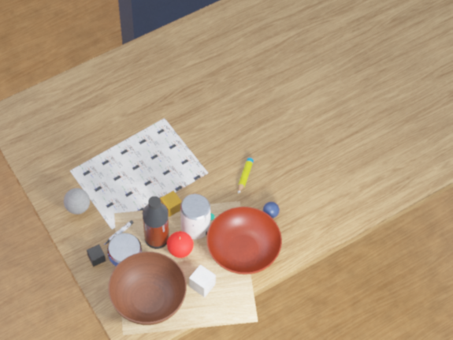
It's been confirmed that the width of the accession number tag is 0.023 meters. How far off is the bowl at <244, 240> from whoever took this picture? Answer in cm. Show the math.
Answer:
Actual span ≈ 18.6 cm
Endpoints: (206, 240), (281, 240)
Span in pixels = 281 − 206 = 75 px
Focal length ≈ 1050 px
Distance from the camera = focal length × actual span / span in pixels = 1050 × 18.6 / 75 = 260.4 cm
